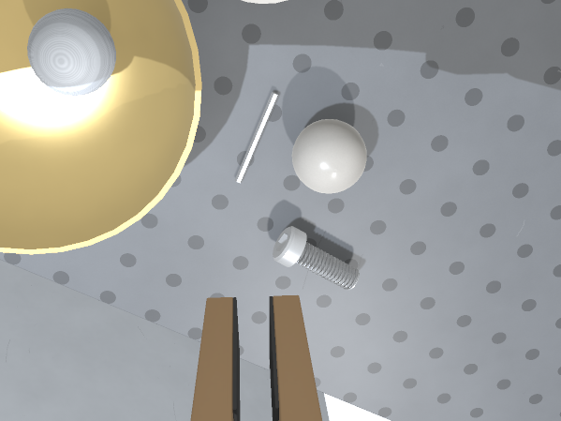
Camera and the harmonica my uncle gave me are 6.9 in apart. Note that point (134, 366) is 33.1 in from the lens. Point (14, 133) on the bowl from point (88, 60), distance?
3.4 in
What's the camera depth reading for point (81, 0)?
11.7 in
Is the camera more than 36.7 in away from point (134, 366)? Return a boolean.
false
